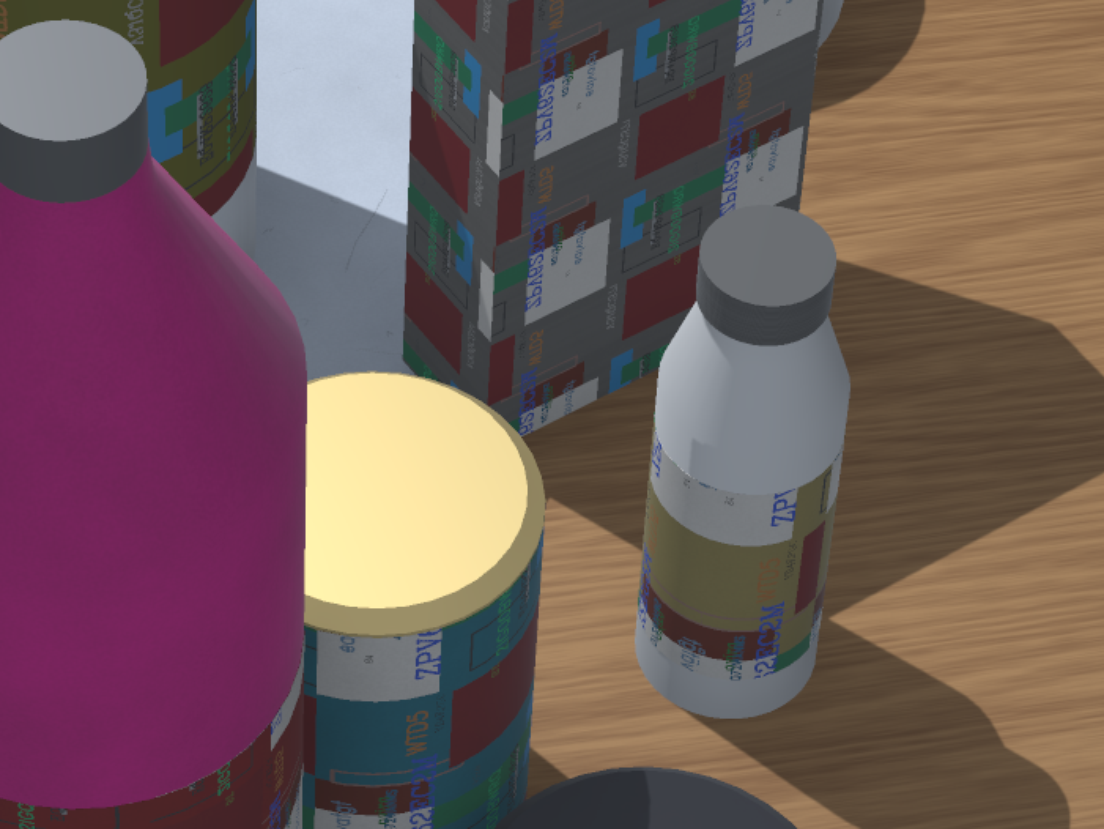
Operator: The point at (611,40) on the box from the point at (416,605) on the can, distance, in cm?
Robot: Around 15.8 centimetres
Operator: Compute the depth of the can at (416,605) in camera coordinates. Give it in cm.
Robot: Around 107.4 centimetres
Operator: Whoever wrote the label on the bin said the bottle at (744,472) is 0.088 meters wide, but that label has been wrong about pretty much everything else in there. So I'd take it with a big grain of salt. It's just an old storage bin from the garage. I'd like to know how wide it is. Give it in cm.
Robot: Around 4.2 centimetres
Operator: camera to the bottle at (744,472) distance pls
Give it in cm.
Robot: Around 112.8 centimetres
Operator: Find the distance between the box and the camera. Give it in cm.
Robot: Around 116.4 centimetres
